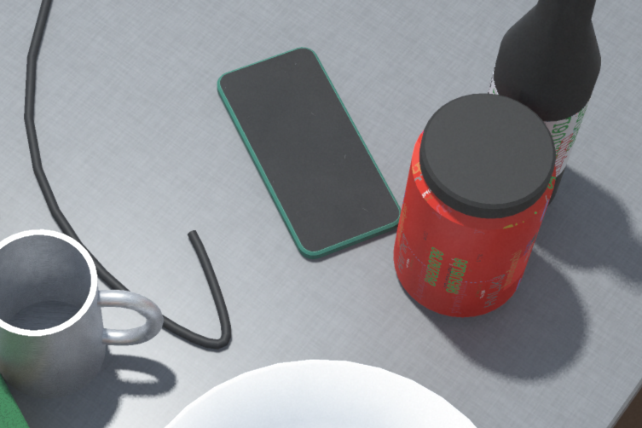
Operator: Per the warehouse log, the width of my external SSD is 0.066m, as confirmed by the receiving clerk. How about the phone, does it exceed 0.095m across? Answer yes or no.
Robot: No
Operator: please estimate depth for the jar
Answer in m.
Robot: Roughly 0.943m
